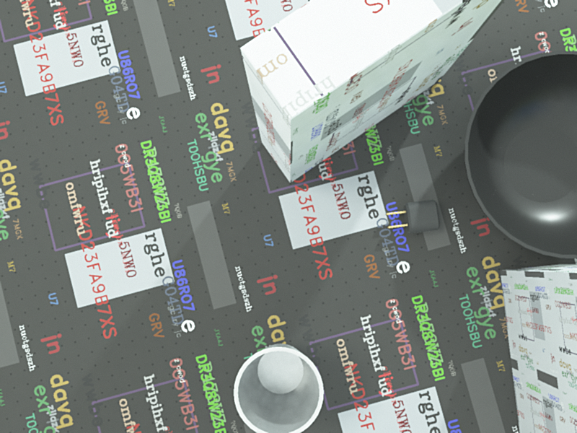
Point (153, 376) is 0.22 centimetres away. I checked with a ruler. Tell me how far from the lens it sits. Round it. It looks closer to 61 centimetres, so I'd double-check that 0.22 centimetres.
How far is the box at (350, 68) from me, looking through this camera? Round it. 35 centimetres.
